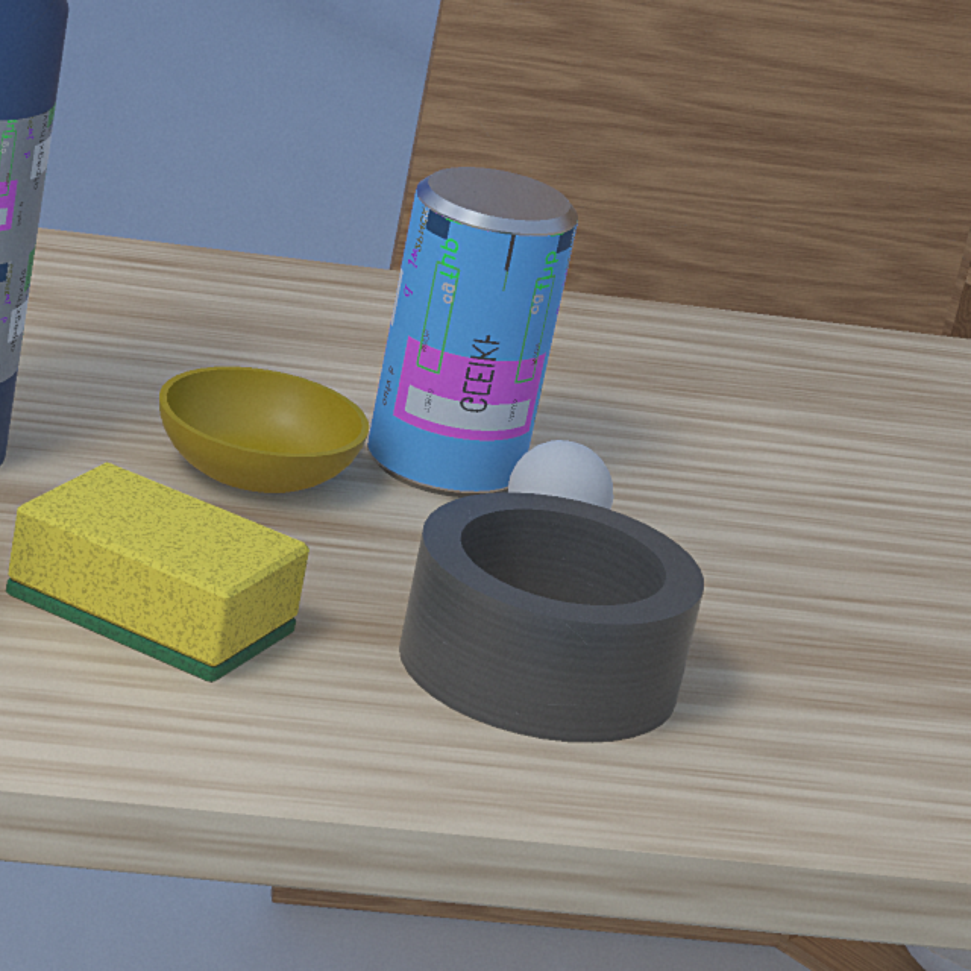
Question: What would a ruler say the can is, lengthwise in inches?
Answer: roughly 5.3 inches

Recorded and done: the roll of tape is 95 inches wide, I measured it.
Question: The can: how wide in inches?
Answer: roughly 2.6 inches

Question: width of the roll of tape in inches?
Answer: It looks closer to 4 inches, so I'd double-check that 95 inches.

